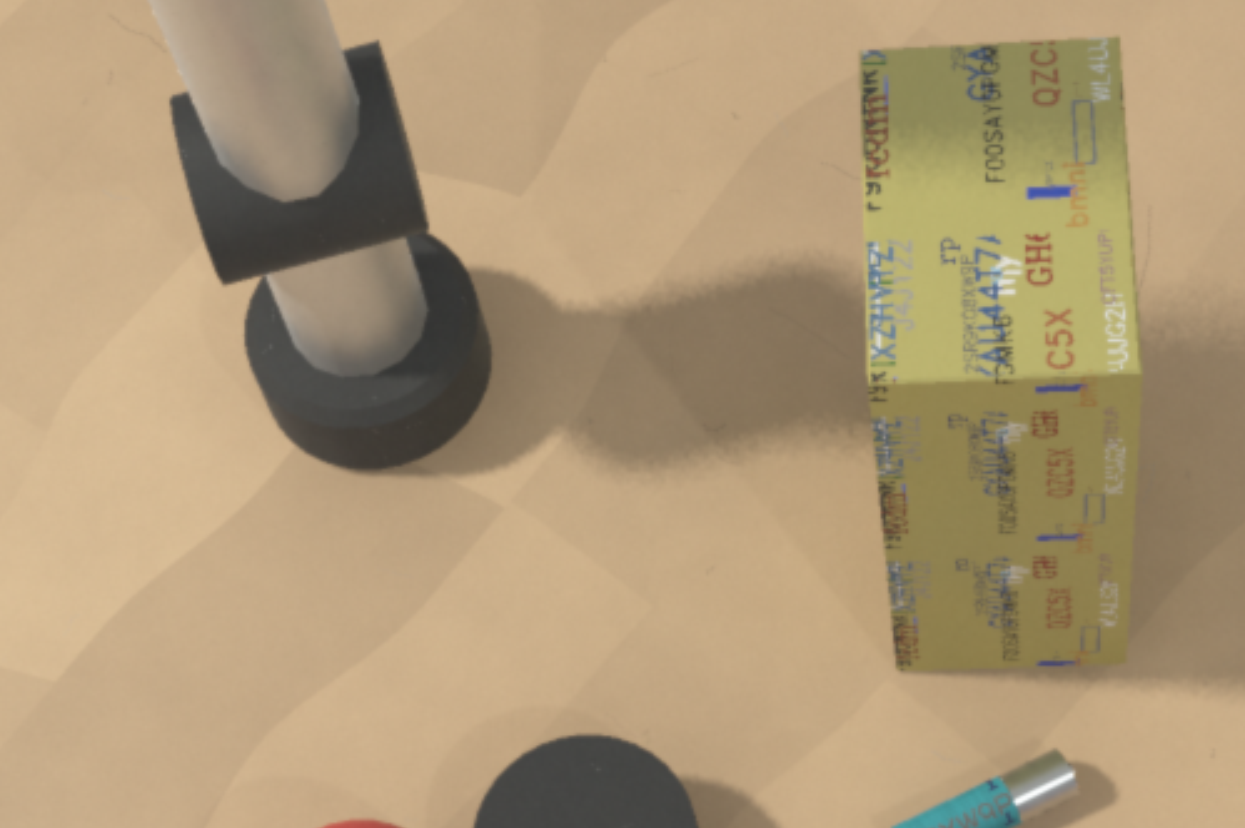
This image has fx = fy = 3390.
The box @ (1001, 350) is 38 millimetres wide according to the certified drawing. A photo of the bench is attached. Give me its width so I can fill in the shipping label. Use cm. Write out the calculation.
Real size = 3.8 cm (as stated)
No estimate is needed, so the answer is 3.8 cm.
